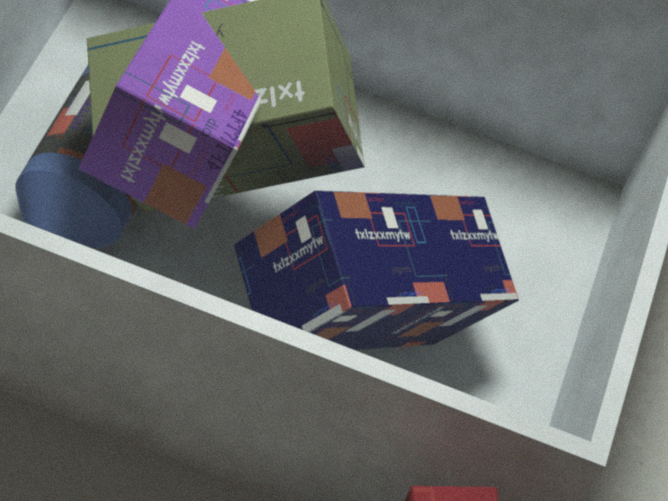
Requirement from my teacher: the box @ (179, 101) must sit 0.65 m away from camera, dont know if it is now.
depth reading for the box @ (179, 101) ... 0.704 m.
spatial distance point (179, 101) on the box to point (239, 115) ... 0.031 m.
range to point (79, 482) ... 0.781 m.
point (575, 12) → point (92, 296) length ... 0.335 m.
